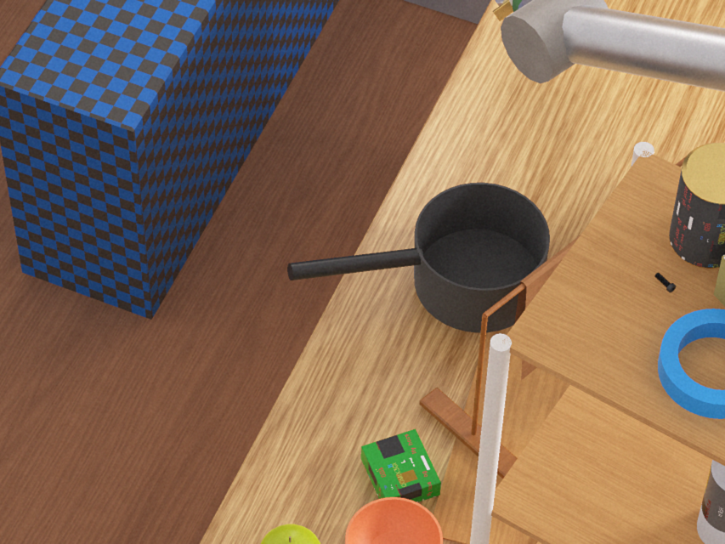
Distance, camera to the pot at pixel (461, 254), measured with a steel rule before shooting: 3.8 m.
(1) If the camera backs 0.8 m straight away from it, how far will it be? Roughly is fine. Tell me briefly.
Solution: That would be 4.6 m.
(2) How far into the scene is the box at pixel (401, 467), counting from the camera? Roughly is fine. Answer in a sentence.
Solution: The box at pixel (401, 467) has a depth from the camera of 3.5 m.
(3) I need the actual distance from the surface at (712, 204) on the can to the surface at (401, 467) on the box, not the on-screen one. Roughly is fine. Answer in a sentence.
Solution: A string stretched from the surface at (712, 204) on the can to the surface at (401, 467) on the box would measure 0.9 m.
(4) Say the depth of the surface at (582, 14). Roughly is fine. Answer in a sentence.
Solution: In camera coordinates, the surface at (582, 14) has a depth of 3.7 m.
